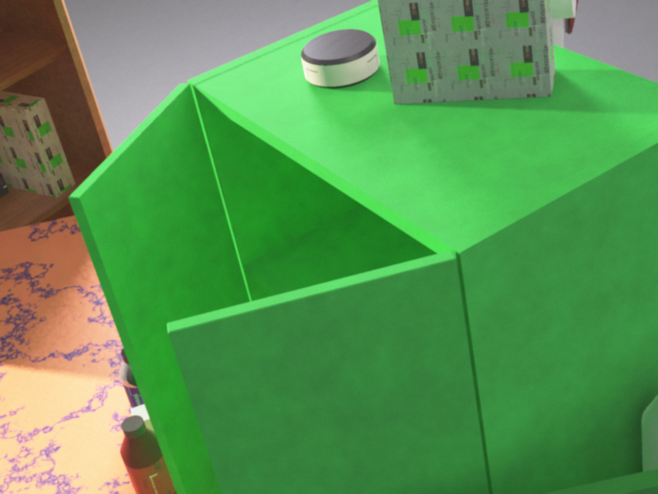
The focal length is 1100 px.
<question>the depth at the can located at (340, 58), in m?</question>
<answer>Around 1.187 meters.</answer>
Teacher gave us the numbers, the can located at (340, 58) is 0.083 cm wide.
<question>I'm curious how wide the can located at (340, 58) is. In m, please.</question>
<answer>About 0.083 meters, going by the photo. Is 0.083 cm a typo?</answer>
